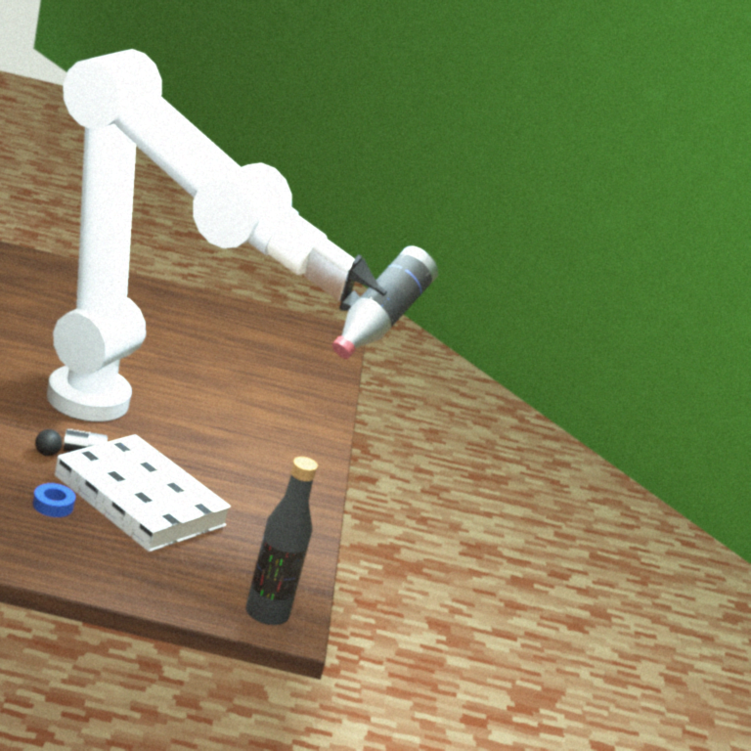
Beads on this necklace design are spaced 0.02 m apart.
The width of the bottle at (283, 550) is 0.06 m.
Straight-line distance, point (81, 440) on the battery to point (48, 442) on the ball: 0.05 m.
